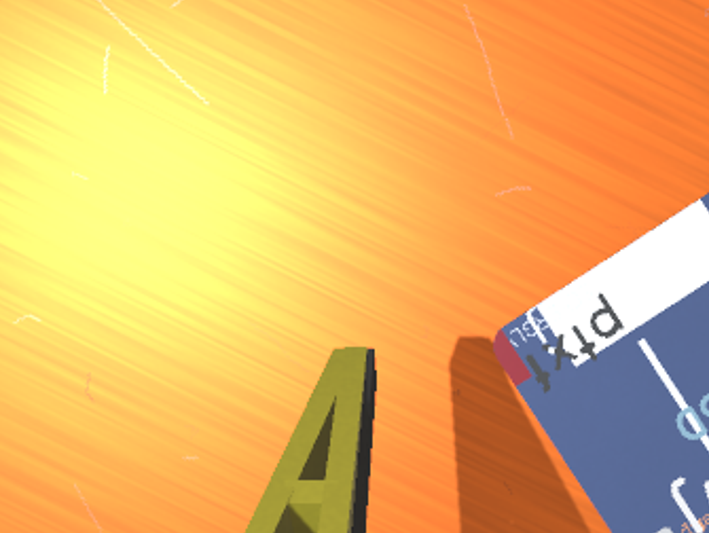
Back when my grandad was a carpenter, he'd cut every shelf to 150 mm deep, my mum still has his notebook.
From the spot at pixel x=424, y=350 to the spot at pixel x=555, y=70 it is 44 mm.
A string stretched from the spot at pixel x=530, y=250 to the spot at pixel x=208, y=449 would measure 55 mm.
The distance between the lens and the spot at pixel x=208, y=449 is 146 mm.
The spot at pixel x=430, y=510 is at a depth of 142 mm.
